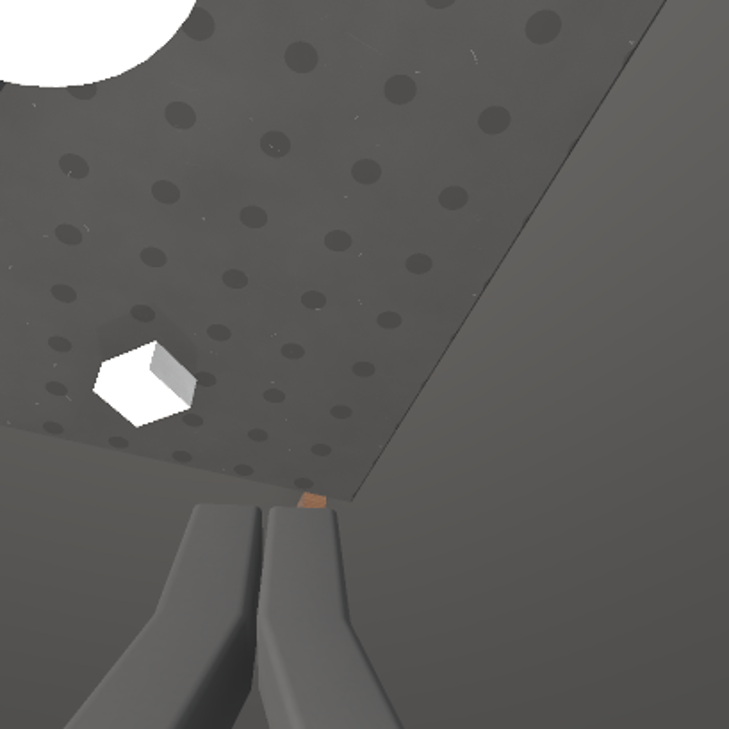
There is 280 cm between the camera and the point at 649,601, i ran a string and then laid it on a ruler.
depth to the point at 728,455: 215.8 cm.
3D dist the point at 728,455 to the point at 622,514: 36.7 cm.
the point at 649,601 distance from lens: 280 cm.
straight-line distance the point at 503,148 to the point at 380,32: 9.7 cm.
